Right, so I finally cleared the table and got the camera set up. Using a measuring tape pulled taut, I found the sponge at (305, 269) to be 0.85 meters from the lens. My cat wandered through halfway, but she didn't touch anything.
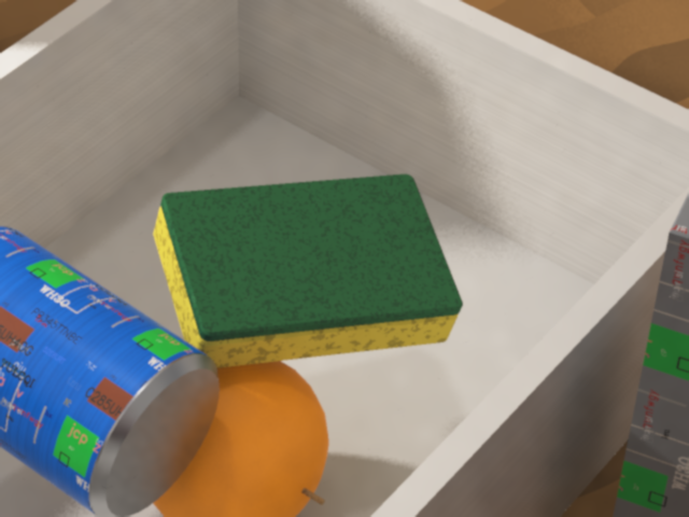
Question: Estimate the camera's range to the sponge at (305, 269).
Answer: The answer is 0.85 meters.

